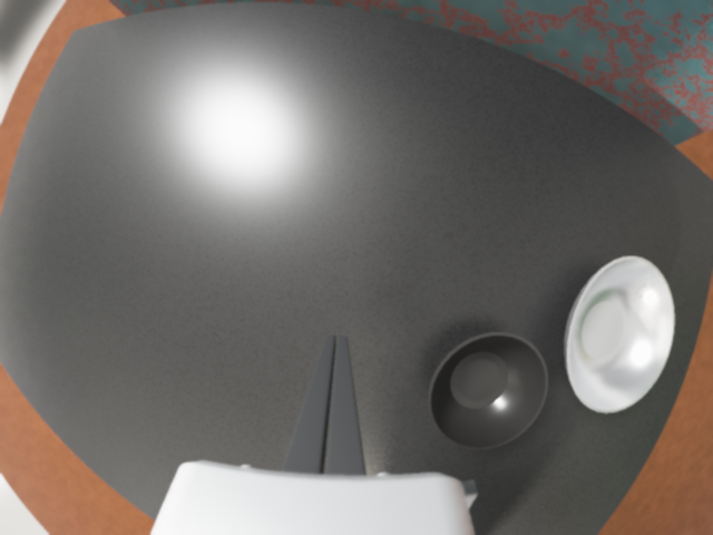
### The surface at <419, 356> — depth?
about 30.6 cm

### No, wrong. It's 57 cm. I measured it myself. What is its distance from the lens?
57 cm

